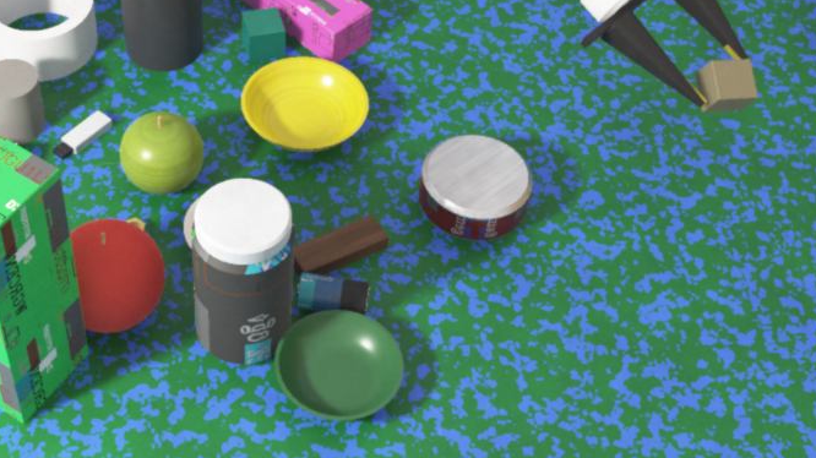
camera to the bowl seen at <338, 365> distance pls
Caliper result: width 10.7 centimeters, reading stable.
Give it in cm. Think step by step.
Real size = 10.7 cm (as stated)
Edge pixels: (275, 365), (402, 365)
Size in pixels = 402 - 275 = 127 px
Focal length ~ 1310 px
Distance from the camera = focal length * real size / size in pixels = 1310 * 10.7 / 127 = 110.4 cm
